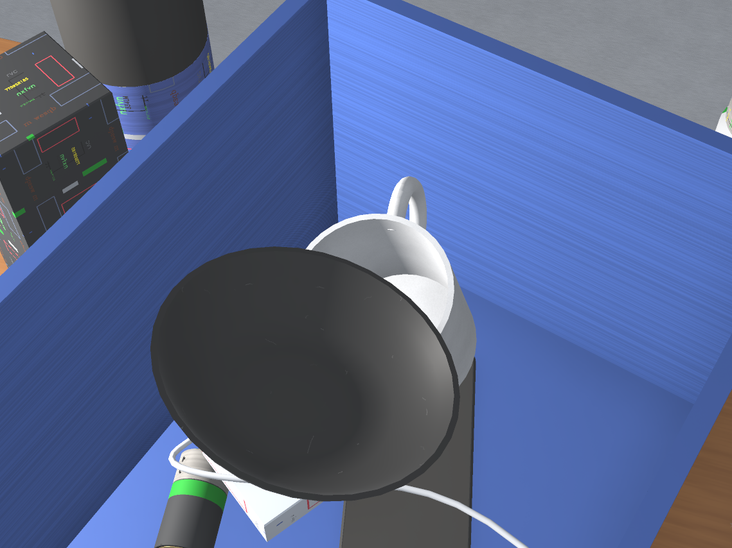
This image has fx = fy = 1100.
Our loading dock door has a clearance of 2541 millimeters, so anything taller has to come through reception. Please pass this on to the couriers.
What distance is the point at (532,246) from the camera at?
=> 678 millimeters.
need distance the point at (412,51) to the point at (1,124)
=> 226 millimeters.
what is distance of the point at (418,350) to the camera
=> 538 millimeters.
